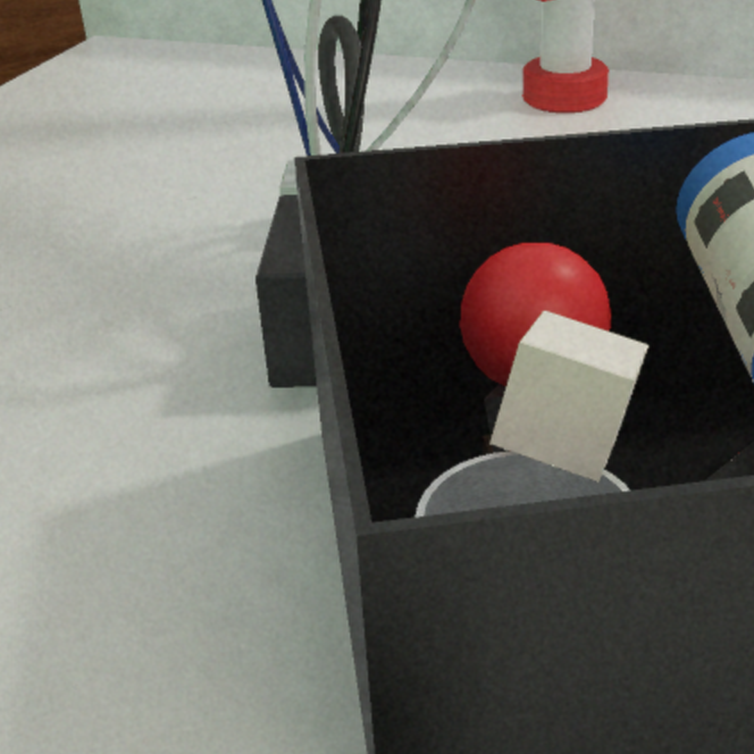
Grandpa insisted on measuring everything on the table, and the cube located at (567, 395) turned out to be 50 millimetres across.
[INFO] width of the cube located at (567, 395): 50 millimetres.
